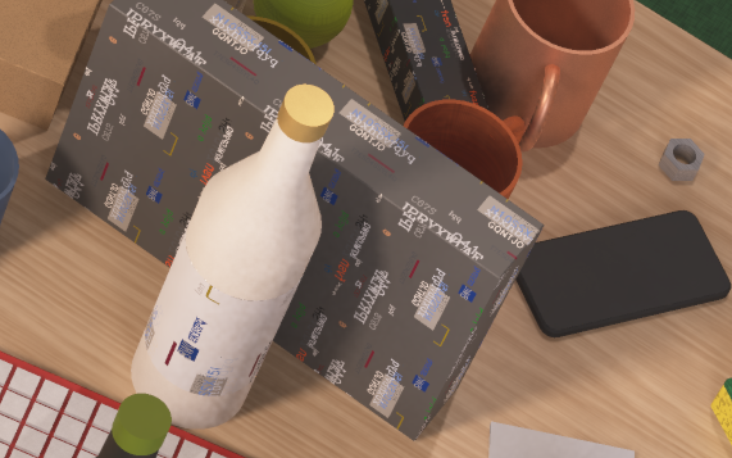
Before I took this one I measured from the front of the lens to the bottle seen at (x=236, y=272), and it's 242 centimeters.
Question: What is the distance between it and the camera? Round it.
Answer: 242 centimeters.

